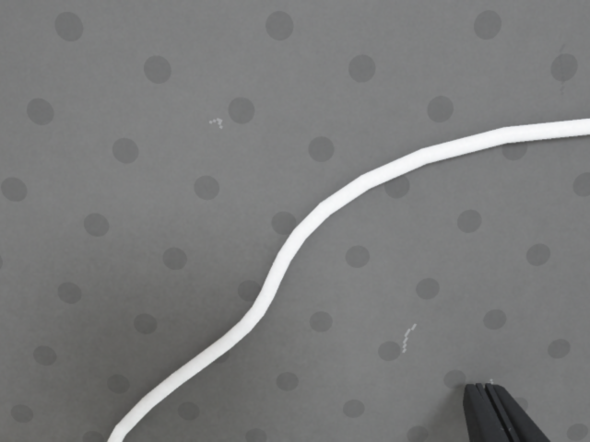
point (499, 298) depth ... 13.2 centimetres.
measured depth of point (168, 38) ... 11.4 centimetres.
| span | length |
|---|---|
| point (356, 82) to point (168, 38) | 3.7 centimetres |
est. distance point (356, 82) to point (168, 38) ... 3.7 centimetres.
